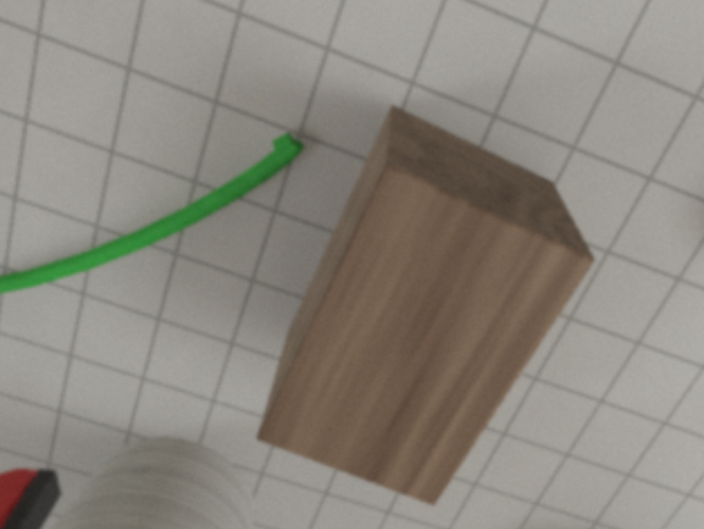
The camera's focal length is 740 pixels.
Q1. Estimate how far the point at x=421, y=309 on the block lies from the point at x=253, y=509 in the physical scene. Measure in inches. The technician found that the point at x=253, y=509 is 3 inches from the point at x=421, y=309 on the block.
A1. 3 inches

